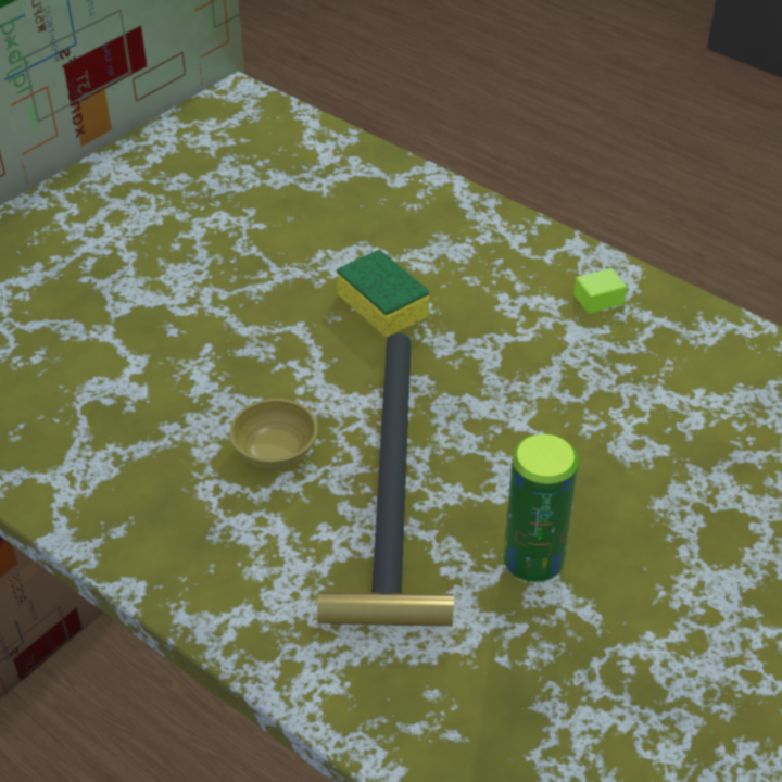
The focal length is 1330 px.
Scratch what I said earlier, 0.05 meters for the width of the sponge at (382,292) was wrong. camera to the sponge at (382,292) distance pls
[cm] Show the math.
Physical span ≈ 6.4 cm
Opposite edges: (361, 315), (402, 269)
Span in pixels = √((402 − 361)² + (315 − 269)²) = 62 px
Depth = focal length × physical span ÷ span in pixels = 1330 × 6.4 ÷ 62 = 137.3 cm
